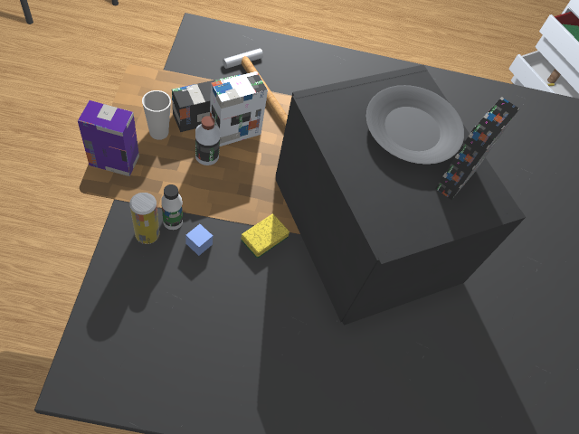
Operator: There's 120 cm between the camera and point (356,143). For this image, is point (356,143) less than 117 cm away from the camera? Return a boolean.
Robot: False
